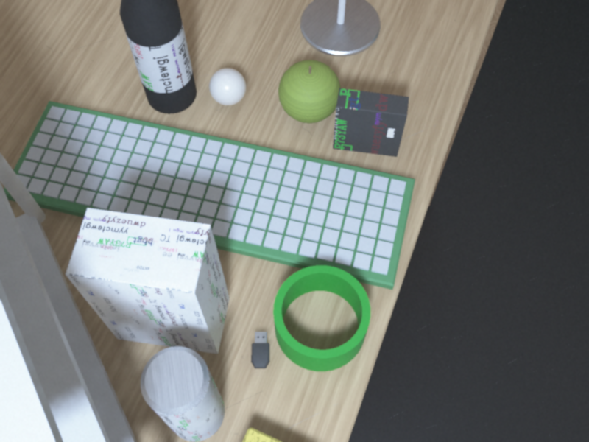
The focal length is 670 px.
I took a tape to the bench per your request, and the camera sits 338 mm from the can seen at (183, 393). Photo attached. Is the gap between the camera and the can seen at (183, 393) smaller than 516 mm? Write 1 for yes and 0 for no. 1
